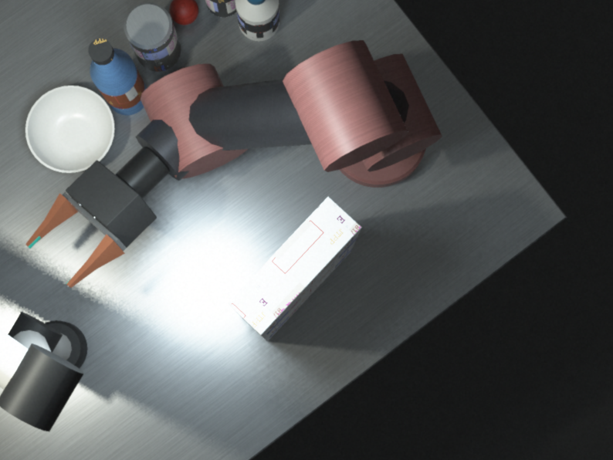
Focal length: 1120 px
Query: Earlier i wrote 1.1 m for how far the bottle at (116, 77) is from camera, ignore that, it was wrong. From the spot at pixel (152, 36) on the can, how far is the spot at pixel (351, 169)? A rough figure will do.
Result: 0.3 m
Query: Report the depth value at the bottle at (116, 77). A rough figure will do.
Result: 1.5 m
